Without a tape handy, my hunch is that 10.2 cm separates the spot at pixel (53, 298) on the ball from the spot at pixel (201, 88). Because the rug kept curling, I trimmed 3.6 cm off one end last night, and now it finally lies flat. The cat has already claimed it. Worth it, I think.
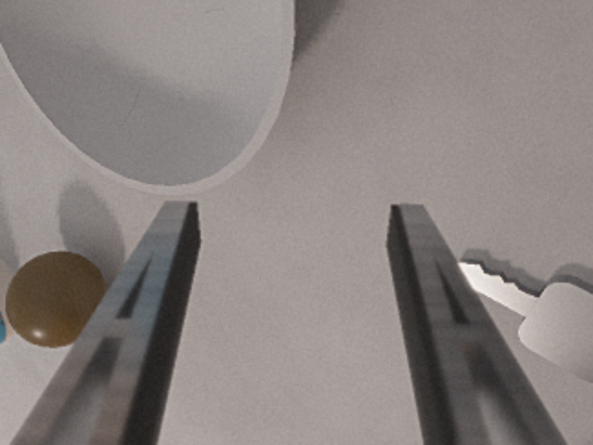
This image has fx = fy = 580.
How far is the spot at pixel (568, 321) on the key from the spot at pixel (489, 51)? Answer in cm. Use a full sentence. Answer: The 3D distance between the spot at pixel (568, 321) on the key and the spot at pixel (489, 51) comes to 6.9 cm.
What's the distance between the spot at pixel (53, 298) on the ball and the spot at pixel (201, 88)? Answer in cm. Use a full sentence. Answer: As the crow flies, the spot at pixel (53, 298) on the ball to the spot at pixel (201, 88) is 11.1 cm.
